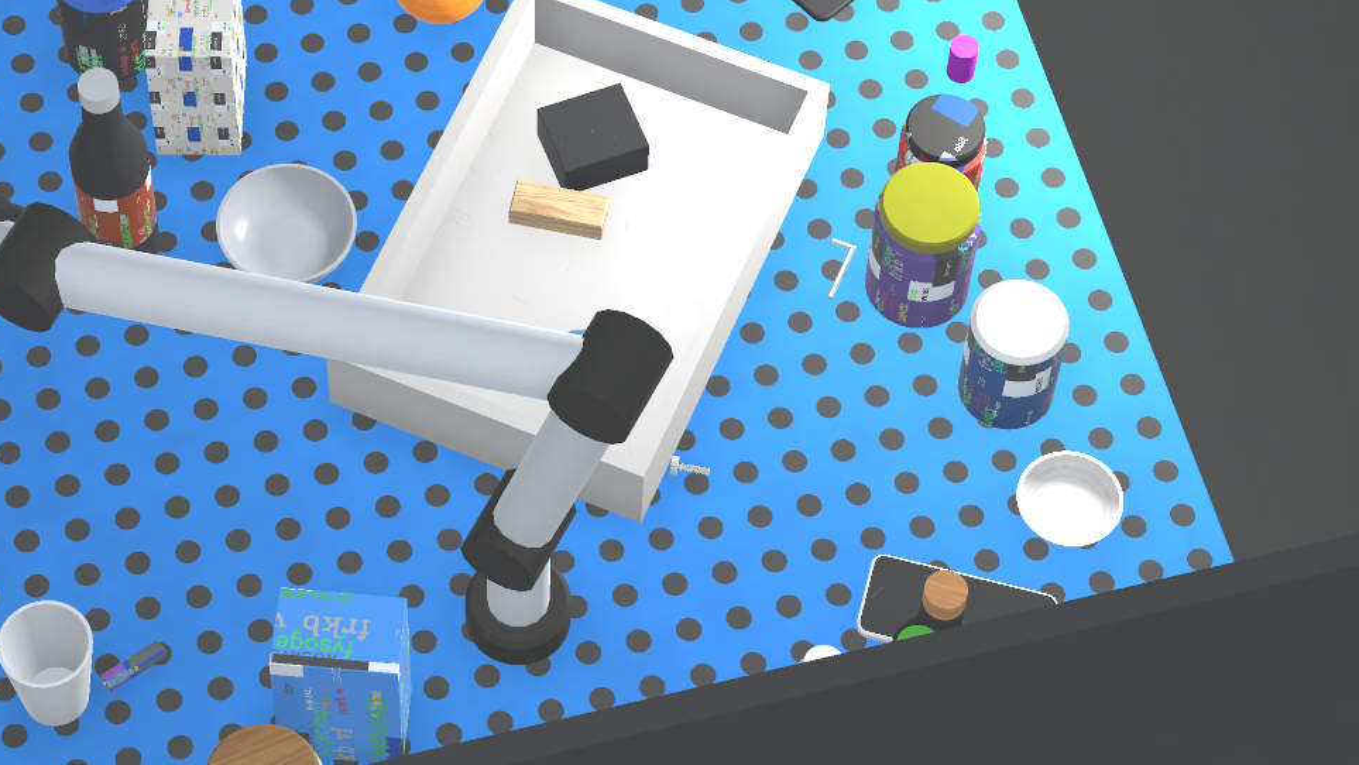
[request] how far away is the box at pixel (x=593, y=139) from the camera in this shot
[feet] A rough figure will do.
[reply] 11 ft
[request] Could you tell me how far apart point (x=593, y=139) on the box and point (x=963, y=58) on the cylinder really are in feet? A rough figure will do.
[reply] 1 ft
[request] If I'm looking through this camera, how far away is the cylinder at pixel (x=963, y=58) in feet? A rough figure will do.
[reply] 11 ft
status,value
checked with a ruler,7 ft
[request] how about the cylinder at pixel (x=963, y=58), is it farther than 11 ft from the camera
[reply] no
